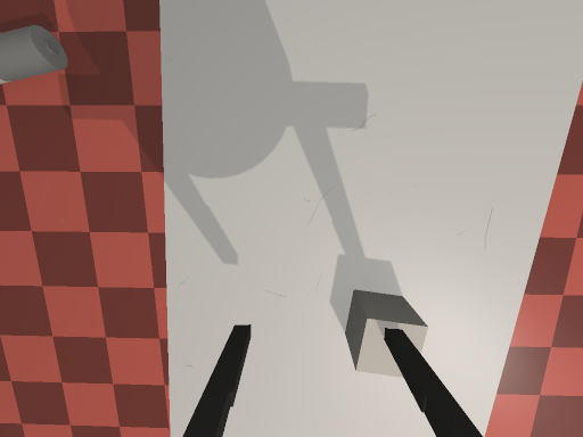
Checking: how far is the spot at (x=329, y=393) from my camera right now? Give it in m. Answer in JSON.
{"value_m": 0.166}

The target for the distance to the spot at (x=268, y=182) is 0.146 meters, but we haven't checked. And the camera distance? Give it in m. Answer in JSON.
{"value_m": 0.141}

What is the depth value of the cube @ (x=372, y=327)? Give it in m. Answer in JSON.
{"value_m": 0.123}

